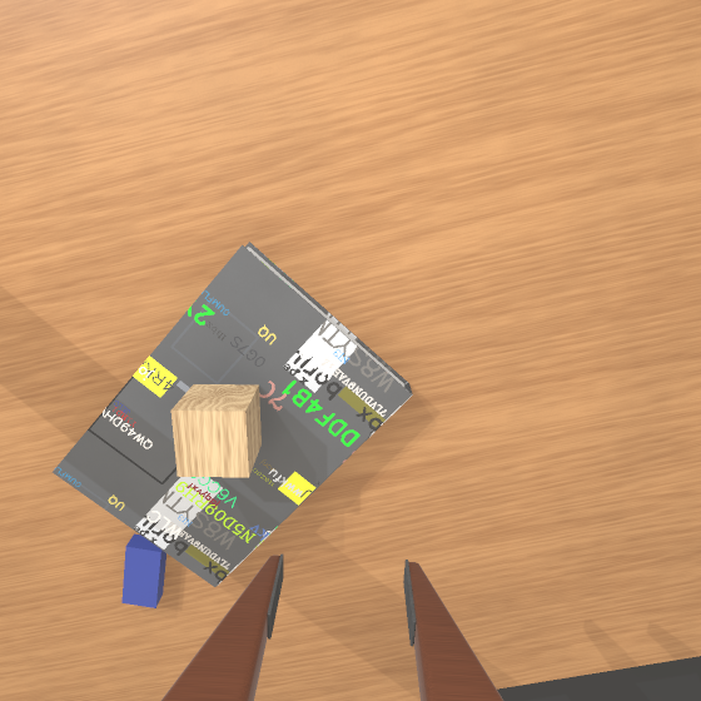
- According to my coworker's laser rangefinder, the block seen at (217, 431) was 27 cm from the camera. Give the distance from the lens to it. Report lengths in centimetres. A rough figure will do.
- 27 cm
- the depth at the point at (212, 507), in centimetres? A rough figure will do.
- 33 cm
